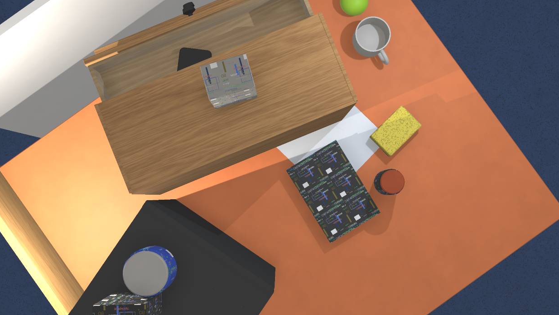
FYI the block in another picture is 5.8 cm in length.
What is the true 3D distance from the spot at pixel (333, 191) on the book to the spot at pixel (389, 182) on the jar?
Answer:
Roughly 16 cm.
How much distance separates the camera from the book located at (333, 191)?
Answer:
Roughly 200 cm.
